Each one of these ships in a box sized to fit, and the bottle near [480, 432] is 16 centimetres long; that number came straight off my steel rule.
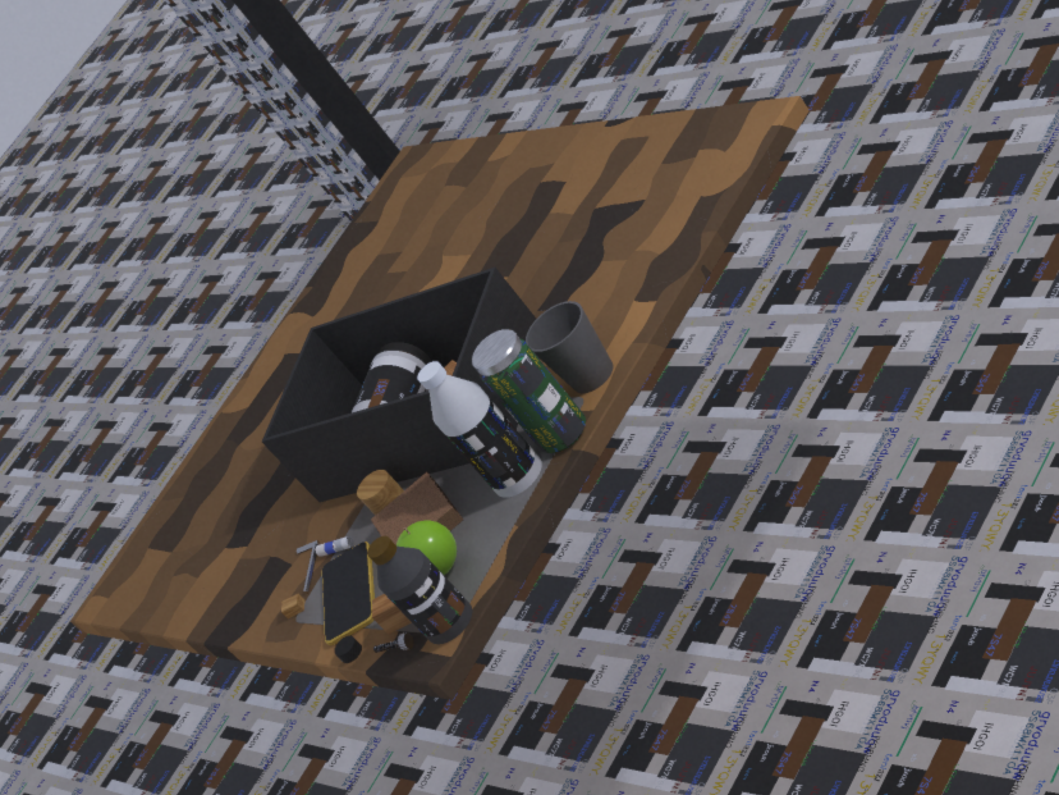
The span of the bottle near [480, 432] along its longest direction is 16 centimetres.
